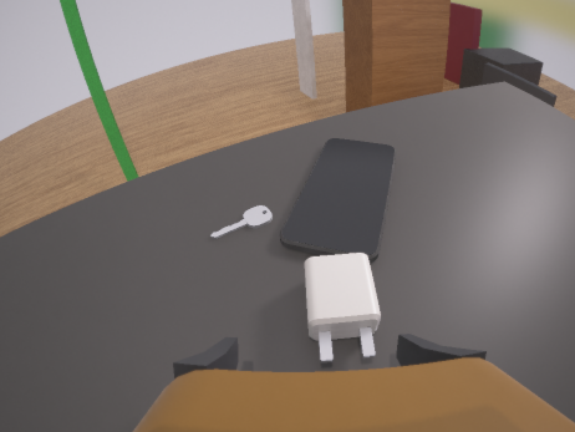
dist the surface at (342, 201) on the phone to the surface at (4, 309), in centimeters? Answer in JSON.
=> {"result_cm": 31.4}
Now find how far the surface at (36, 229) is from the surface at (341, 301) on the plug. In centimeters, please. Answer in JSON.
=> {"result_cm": 32.3}
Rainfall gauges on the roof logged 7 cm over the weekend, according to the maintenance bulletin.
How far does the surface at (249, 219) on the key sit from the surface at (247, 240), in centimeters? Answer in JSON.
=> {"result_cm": 2}
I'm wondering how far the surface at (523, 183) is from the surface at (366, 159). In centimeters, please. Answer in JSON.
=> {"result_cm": 16.4}
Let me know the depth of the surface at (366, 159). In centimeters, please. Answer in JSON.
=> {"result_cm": 28.4}
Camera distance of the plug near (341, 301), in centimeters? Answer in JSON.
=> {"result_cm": 16.3}
